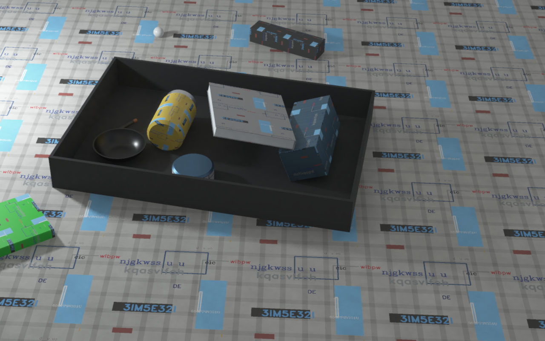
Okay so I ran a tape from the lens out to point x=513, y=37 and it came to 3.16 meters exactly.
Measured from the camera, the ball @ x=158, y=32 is 3.06 meters away.
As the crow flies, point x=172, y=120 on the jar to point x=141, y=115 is 0.22 meters.
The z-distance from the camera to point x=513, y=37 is 3.16 meters.
